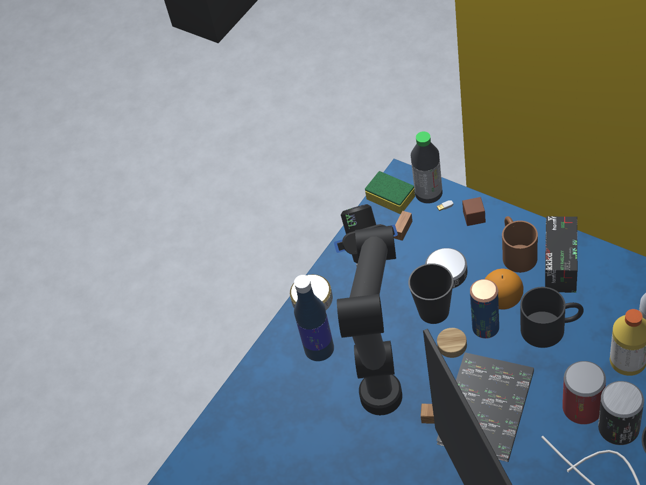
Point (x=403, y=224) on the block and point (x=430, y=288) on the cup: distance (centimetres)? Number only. 18
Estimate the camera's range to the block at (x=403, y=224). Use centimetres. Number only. 250
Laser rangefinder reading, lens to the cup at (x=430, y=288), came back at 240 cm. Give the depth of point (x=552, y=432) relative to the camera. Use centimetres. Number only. 221
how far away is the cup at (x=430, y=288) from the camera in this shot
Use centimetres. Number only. 240
